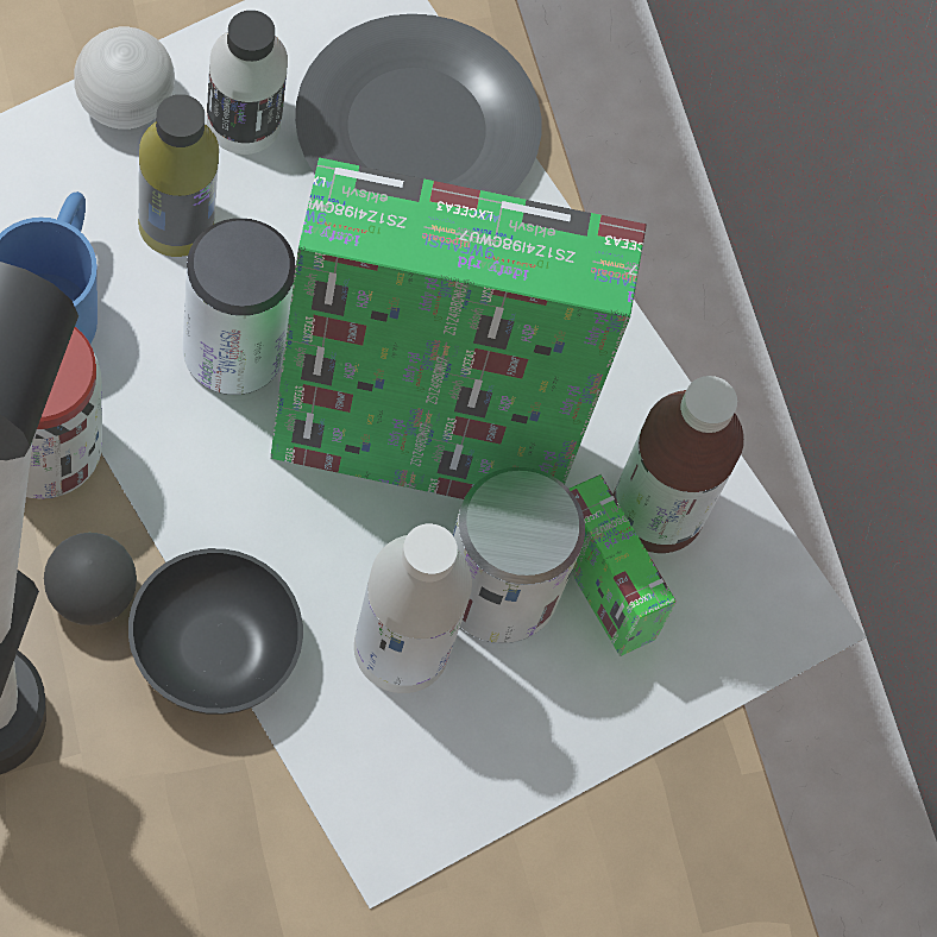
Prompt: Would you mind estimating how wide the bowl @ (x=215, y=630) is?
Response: roughly 0.3 ft

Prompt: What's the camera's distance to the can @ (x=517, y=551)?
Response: 5.1 ft from the camera.

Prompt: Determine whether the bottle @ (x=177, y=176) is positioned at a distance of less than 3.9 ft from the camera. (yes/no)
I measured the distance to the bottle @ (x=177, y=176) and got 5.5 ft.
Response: no

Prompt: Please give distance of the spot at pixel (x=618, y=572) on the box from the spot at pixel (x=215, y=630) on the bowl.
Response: 0.8 ft

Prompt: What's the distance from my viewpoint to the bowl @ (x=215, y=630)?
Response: 5.5 ft.

